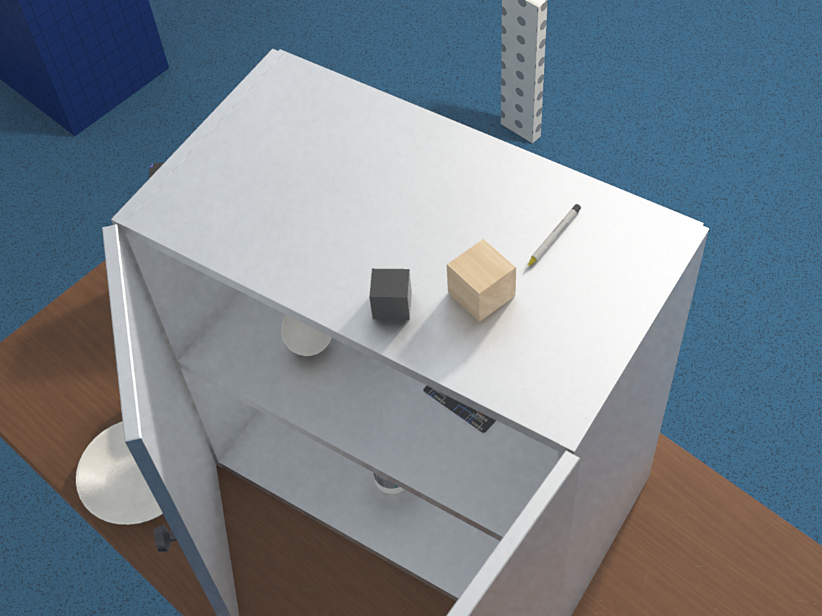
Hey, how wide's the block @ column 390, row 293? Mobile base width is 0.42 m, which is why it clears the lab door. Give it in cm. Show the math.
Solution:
Distance ≈ 102.6 cm
Edge pixels: (369, 293), (411, 293)
Size in pixels = 411 - 369 = 42 px
Focal length ≈ 1190 px
Physical size = distance · size in pixels / focal length = 102.6 · 42 / 1190 = 3.6 cm
